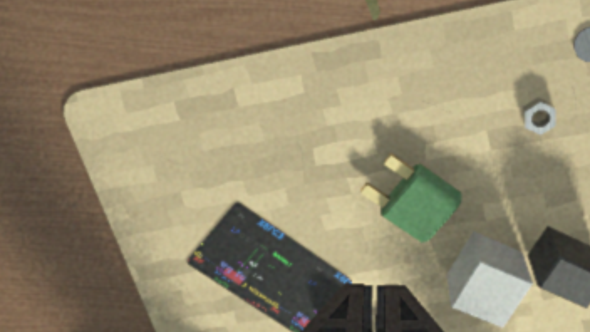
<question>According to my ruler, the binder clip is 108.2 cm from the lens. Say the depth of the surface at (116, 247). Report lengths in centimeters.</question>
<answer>The surface at (116, 247) is at a depth of 44.3 cm.</answer>
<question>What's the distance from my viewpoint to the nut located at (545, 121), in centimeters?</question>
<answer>The camera sees the nut located at (545, 121) at a depth of 37.2 cm.</answer>
